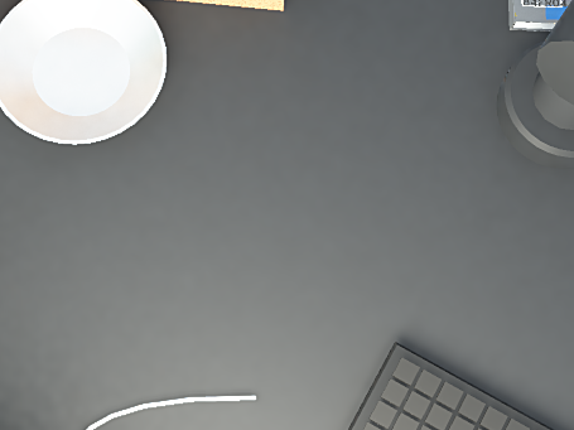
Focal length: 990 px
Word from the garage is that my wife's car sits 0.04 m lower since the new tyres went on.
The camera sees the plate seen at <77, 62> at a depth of 0.84 m.
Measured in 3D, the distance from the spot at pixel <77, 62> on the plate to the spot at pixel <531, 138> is 0.38 m.
